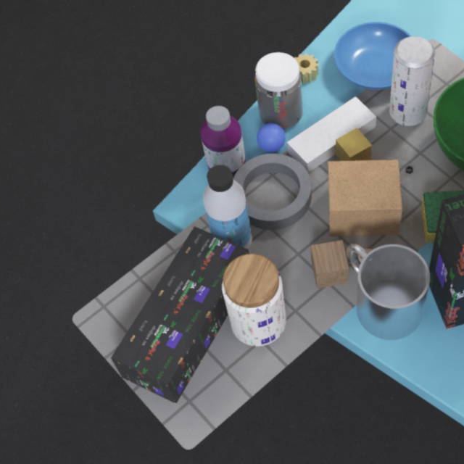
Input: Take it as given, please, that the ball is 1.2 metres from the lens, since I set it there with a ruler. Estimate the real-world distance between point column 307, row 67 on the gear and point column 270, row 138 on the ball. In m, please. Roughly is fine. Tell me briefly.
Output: 0.14 metres
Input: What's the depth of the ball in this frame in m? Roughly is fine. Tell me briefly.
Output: It's 1.2 metres away.
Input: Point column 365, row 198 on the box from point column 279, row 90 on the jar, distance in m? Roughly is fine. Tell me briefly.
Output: I get 0.19 metres.
